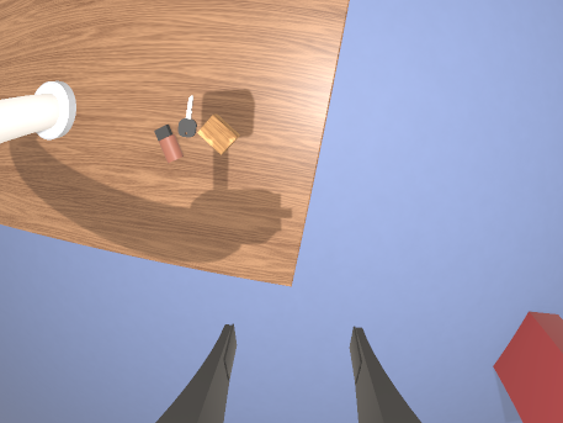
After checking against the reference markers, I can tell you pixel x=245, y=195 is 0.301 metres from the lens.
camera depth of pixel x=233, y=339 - 0.089 metres
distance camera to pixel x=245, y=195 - 0.301 metres
